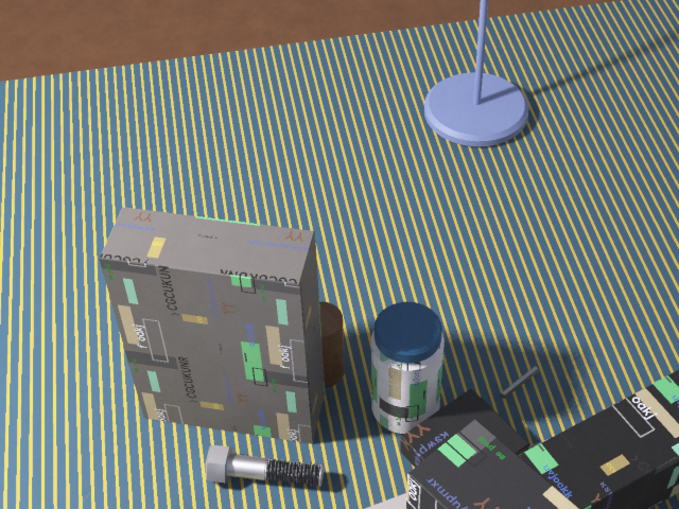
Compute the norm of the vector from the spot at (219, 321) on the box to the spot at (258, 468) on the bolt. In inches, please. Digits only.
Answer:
6
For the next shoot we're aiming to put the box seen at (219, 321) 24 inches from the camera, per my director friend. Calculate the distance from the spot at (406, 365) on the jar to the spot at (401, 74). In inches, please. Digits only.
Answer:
20.7
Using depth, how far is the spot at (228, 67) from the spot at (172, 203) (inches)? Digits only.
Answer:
9.4
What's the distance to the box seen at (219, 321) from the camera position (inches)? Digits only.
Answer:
35.5
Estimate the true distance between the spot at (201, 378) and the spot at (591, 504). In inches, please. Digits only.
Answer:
13.5
